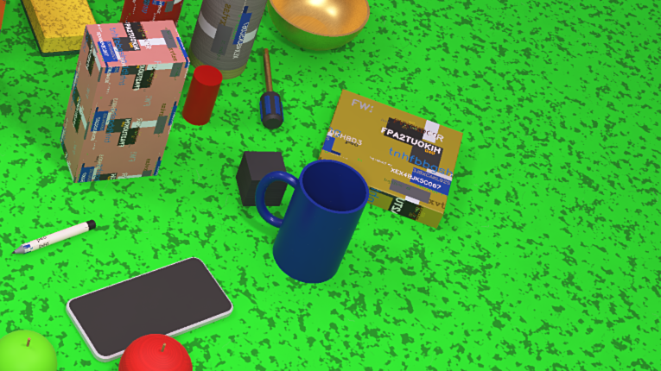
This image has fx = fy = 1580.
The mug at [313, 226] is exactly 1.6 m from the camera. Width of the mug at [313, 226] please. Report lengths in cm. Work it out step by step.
Distance from the camera = 160.0 cm, as given
Endpoints: (254, 193), (351, 235)
Span in pixels = sqrt((351 - 254)^2 + (235 - 193)^2) = 106 px
True span = distance from the camera * span in pixels / focal length = 160.0 * 106 / 1580 = 10.7 cm
